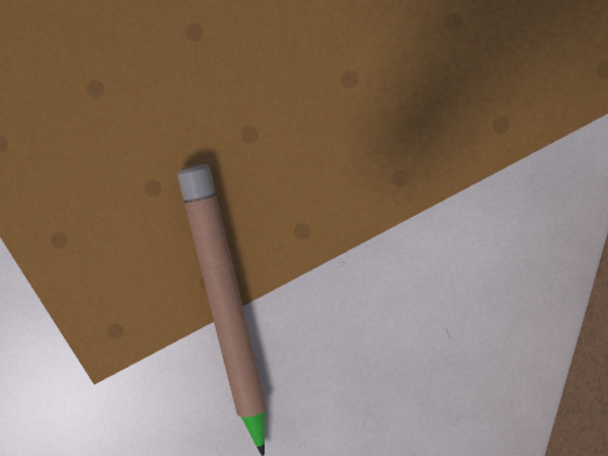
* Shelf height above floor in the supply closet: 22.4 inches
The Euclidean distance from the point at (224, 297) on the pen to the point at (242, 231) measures 0.9 inches.
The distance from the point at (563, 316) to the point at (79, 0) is 7.6 inches.
